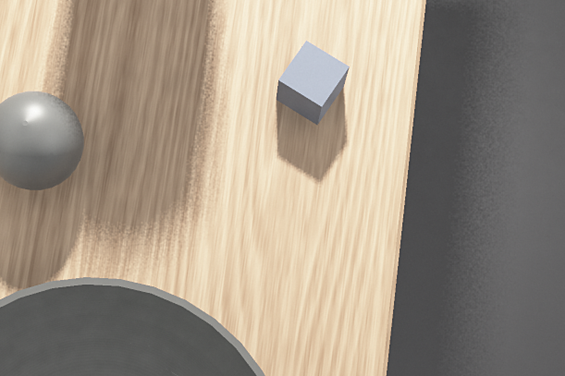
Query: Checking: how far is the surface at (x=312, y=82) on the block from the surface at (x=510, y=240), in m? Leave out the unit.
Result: 0.99
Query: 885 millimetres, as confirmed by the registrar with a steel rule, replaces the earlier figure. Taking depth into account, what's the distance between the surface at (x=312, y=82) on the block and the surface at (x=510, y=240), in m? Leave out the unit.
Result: 0.885
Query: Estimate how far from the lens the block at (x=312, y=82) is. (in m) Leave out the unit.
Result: 0.416
